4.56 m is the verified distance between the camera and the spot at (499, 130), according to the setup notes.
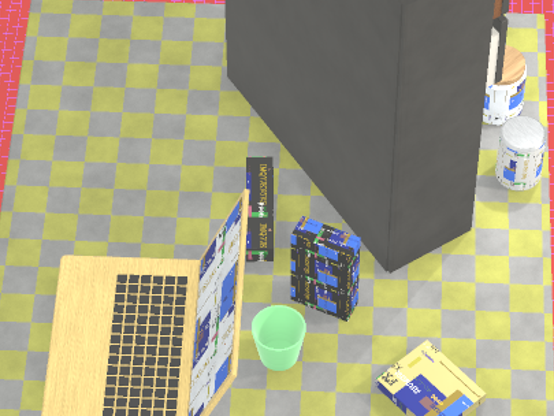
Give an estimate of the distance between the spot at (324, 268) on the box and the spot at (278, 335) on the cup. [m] ~0.17 m
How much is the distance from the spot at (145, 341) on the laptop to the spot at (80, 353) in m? ~0.12 m
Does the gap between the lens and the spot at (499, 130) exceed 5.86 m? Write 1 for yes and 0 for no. 0
